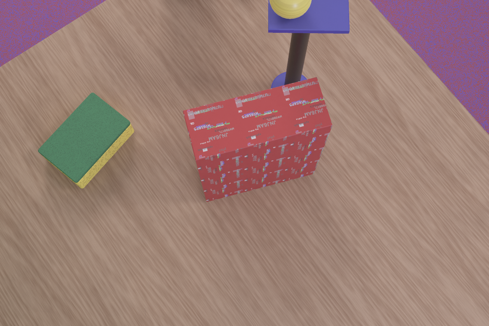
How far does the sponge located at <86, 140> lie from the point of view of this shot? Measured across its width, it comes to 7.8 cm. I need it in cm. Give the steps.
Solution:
Physical span = 7.8 cm, as given
Edges: (65, 120), (109, 159)
Apparent span = √((109 − 65)² + (159 − 120)²) = 59 px
Focal length ≈ 650 px
Distance = focal length × physical span / apparent span = 650 × 7.8 / 59 = 85.9 cm
